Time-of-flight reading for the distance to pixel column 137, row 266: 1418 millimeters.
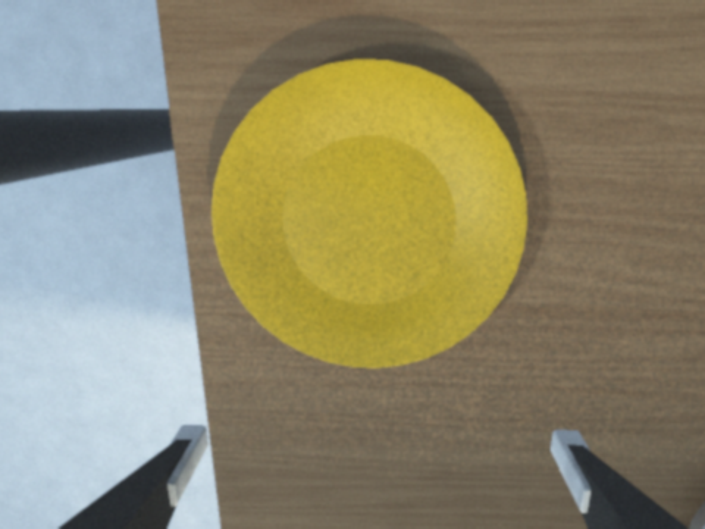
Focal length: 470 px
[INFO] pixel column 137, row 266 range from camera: 1418 millimeters
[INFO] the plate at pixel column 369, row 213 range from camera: 384 millimeters
